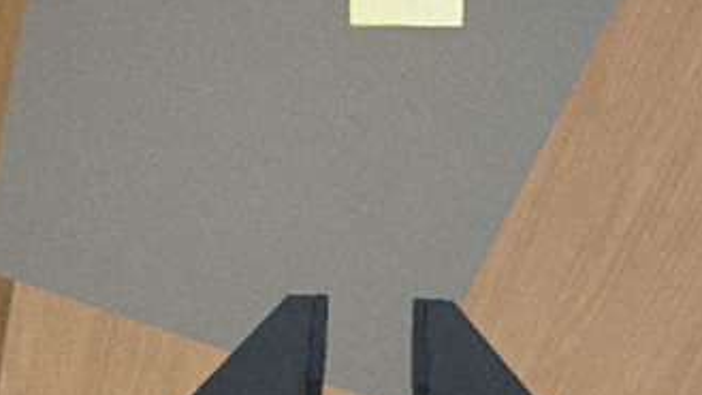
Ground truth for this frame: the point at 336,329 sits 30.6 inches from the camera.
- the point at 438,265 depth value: 29.2 inches.
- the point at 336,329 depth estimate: 30.6 inches.
